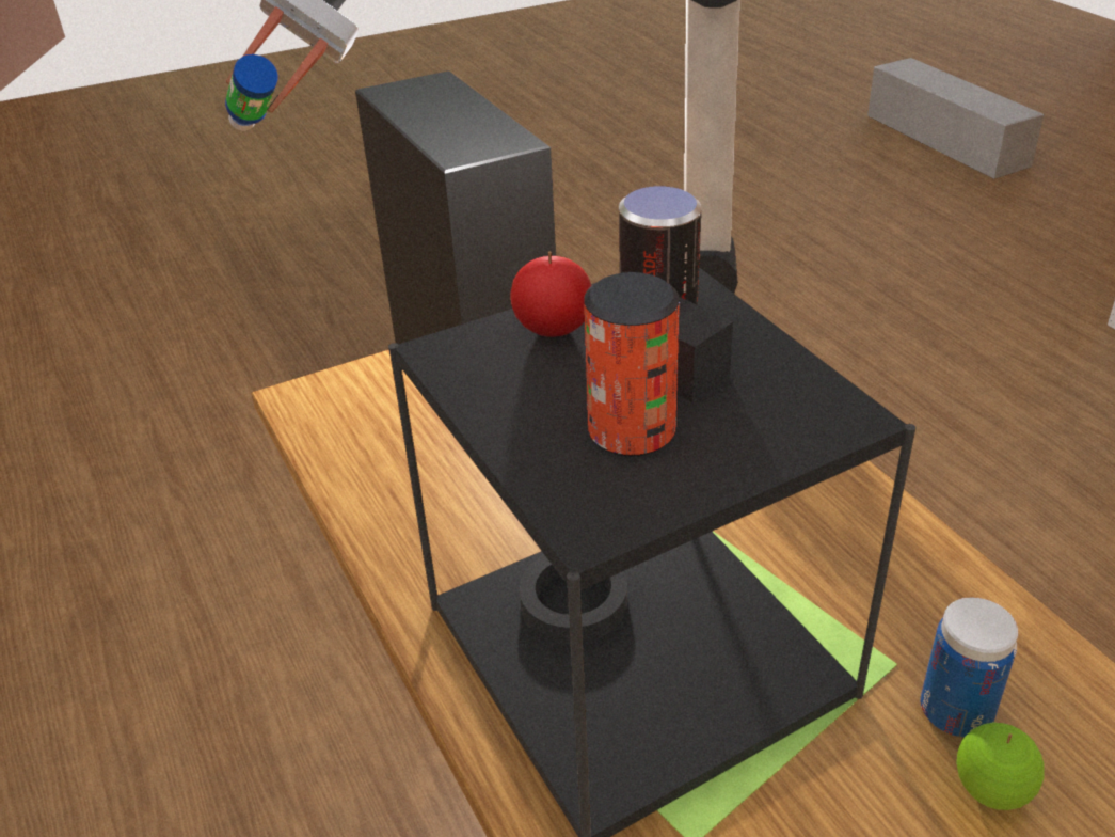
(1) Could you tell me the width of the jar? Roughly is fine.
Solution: Width-wise, the jar comes in at 7cm.
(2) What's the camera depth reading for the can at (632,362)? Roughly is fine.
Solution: In camera coordinates, the can at (632,362) has a depth of 74cm.
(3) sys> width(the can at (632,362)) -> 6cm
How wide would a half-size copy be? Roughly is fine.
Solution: Going by the figure you gave, it's 3cm.
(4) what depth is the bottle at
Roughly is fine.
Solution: The camera depth at the bottle is 113cm.
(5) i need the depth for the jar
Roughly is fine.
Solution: The distance between the lens and the jar is 87cm.
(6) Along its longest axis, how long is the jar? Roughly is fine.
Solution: The longest visible dimension of the jar is 12cm.
